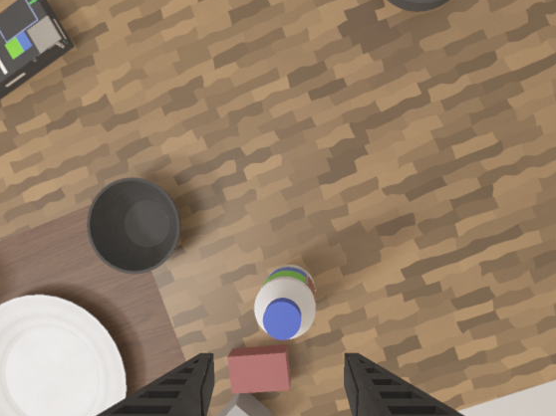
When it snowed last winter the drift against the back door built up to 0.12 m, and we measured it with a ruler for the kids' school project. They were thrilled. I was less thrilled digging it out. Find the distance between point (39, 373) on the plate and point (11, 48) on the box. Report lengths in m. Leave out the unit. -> 0.352
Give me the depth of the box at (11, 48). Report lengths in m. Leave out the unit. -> 0.405
